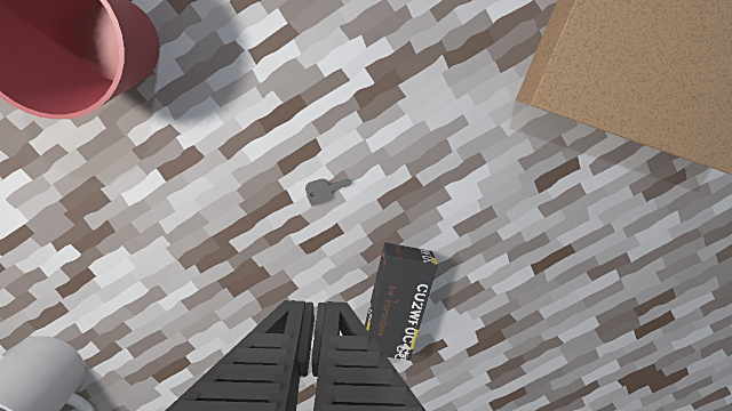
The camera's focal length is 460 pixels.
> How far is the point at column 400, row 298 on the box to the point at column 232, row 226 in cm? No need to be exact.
Roughly 16 centimetres.
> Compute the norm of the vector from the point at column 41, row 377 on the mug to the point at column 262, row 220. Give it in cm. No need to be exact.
Roughly 23 centimetres.
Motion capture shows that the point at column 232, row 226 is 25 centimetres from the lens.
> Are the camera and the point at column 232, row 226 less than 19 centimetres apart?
Nope.
